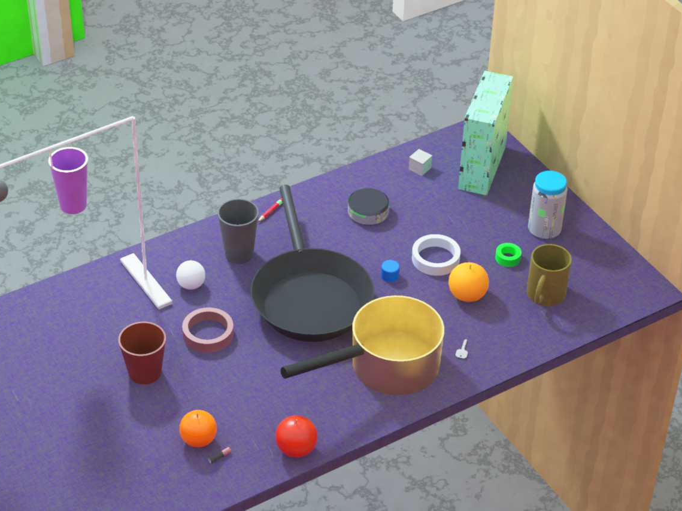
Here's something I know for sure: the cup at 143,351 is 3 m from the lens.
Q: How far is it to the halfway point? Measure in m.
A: 1.5 m
